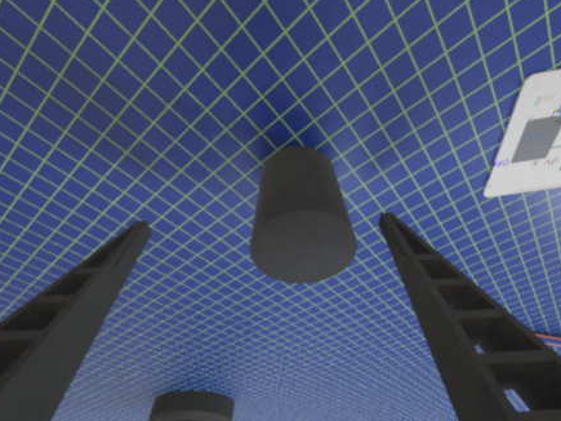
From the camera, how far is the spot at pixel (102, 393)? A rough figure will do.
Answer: roughly 0.28 m
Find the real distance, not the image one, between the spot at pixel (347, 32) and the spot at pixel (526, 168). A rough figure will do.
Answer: roughly 0.1 m
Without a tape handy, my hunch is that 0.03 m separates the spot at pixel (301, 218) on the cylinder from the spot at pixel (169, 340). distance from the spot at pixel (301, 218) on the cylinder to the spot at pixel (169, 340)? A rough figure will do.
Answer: roughly 0.19 m
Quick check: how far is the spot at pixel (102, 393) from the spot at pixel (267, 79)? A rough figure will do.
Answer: roughly 0.36 m
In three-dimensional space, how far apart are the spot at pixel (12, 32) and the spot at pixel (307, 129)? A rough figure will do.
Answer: roughly 0.1 m
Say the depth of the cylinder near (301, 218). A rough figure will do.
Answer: roughly 0.07 m
